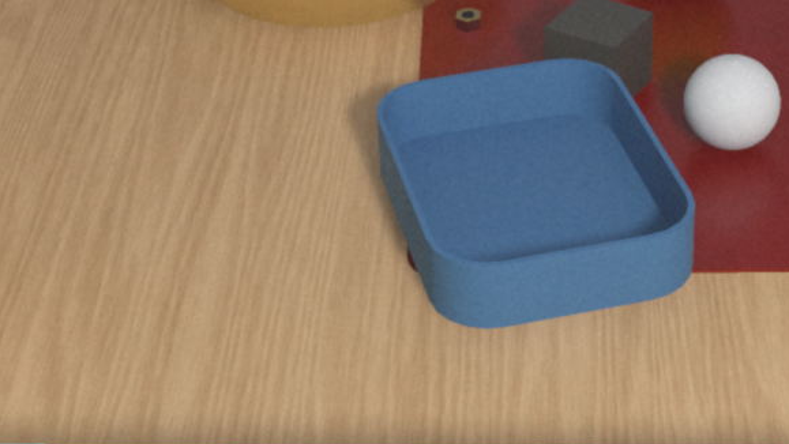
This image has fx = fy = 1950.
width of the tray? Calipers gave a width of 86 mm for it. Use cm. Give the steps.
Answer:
Real span = 8.6 cm (given)
There's nothing to calculate: the width is 8.6 cm.
